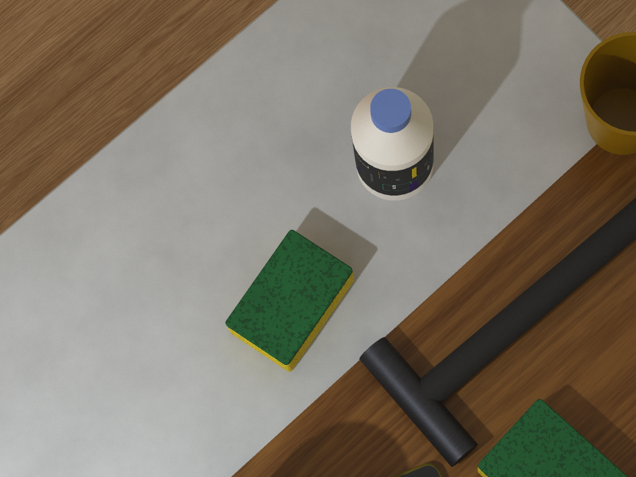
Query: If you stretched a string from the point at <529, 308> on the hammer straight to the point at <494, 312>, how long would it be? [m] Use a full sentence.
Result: The 3D distance between the point at <529, 308> on the hammer and the point at <494, 312> comes to 0.04 metres.
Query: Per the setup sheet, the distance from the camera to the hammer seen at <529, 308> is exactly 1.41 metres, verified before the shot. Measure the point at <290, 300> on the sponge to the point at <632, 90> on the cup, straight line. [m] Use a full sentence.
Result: The Euclidean distance from the point at <290, 300> on the sponge to the point at <632, 90> on the cup measures 0.34 metres.
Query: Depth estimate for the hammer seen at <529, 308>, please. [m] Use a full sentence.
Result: The camera sees the hammer seen at <529, 308> at a depth of 1.41 metres.
